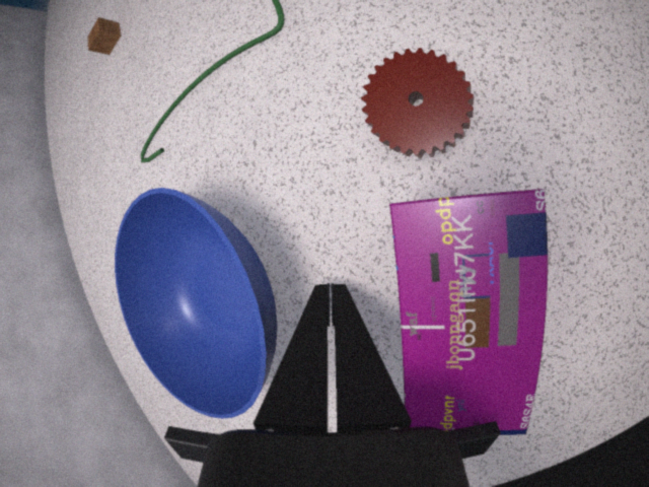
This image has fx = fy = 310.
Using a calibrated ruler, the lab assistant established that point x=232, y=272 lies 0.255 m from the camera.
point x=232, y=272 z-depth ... 0.255 m
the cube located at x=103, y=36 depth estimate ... 0.293 m
